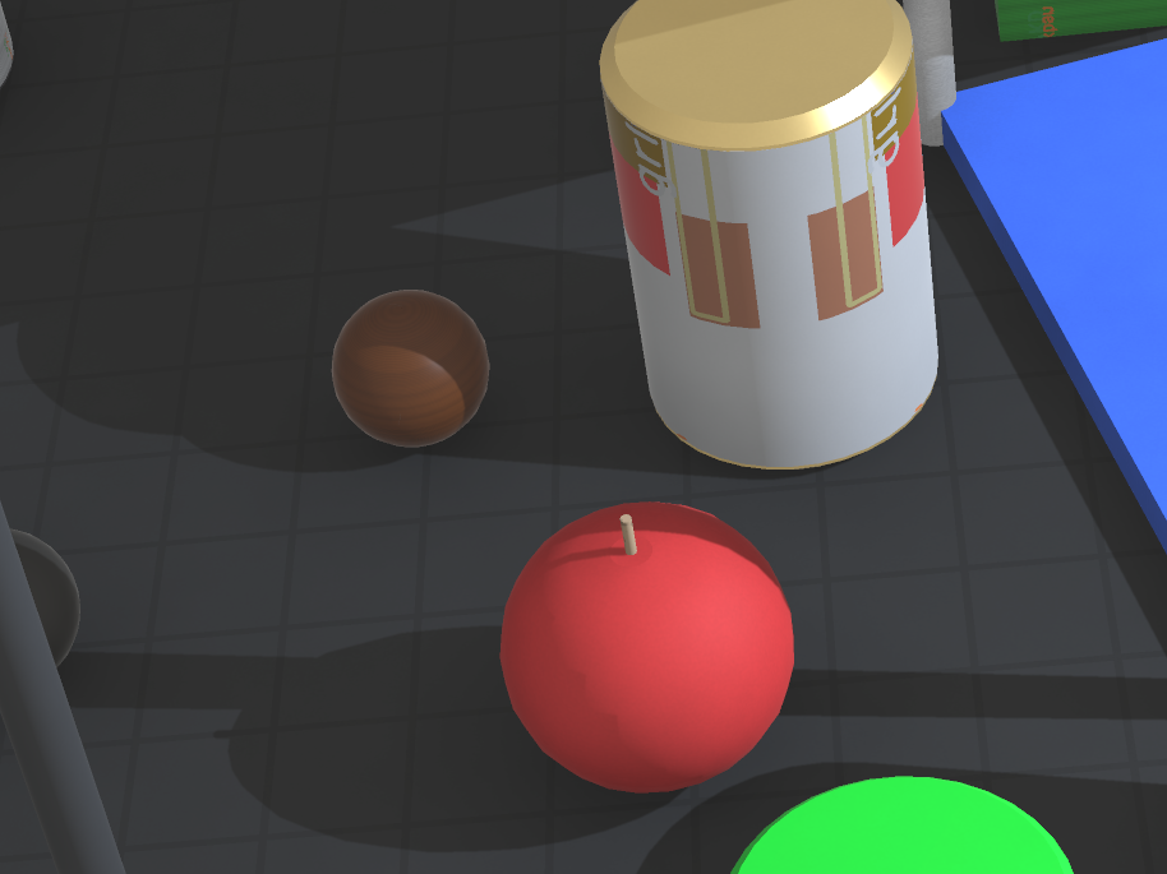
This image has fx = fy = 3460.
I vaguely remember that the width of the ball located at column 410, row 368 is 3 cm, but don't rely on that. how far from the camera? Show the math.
True size ≈ 3.9 cm
Opposite edges: (355, 313), (465, 423)
Size in pixels = √((465 - 355)² + (423 - 313)²) = 156 px
Depth = focal length × true size / size in pixels = 3460 × 3.9 / 156 = 86.5 cm
